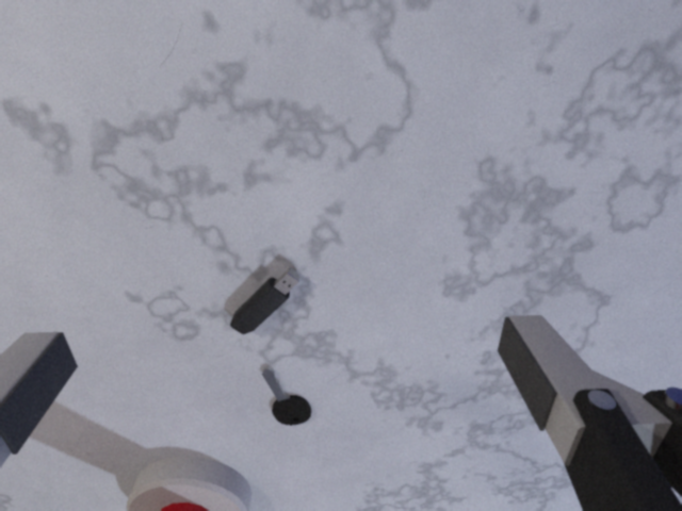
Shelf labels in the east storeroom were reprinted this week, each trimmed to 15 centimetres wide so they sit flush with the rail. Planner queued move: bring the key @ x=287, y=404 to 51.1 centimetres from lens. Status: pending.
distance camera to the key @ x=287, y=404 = 27.7 centimetres
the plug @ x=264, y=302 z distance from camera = 22.8 centimetres
